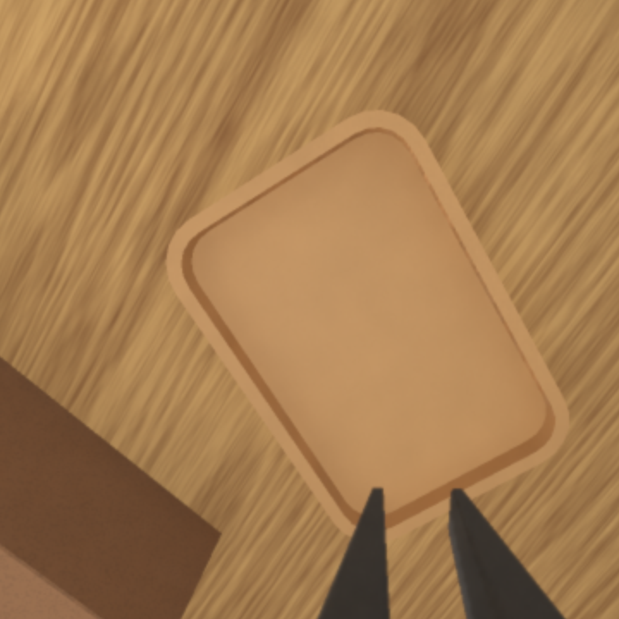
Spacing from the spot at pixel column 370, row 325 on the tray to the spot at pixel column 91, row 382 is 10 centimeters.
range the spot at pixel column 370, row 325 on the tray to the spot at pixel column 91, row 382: 10 centimeters
